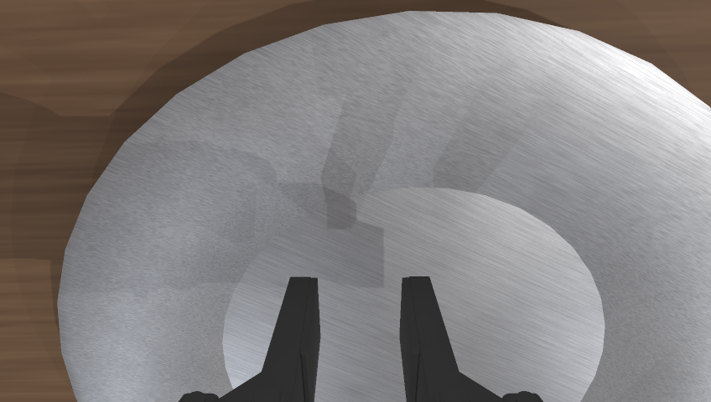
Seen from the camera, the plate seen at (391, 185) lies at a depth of 152 millimeters.
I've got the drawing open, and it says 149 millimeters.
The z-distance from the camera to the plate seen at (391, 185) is 149 millimeters.
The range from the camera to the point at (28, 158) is 151 millimeters.
